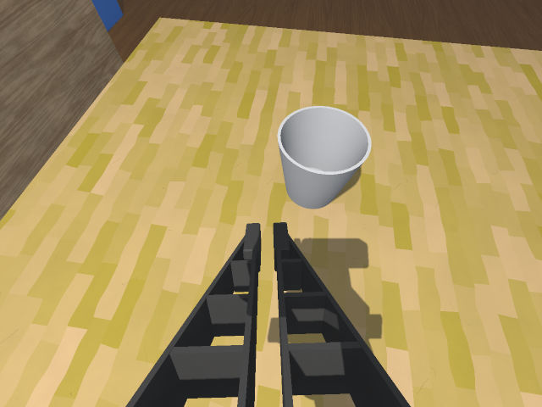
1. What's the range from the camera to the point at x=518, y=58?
roughly 470 millimeters
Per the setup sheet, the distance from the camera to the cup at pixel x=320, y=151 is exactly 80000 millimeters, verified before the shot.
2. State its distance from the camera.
About 306 millimeters, going by the photo. Is 80000 millimeters a typo?
